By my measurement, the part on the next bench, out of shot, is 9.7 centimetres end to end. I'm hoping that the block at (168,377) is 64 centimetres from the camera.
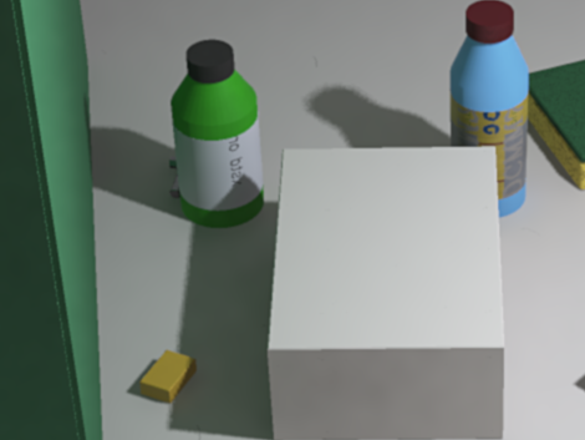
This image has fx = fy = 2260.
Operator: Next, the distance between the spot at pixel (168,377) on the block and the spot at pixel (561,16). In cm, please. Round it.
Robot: 47 centimetres
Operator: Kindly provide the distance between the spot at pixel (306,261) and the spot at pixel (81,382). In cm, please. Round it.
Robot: 21 centimetres
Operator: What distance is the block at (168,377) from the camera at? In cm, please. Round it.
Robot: 135 centimetres
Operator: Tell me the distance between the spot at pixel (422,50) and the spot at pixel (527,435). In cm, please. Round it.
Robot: 40 centimetres
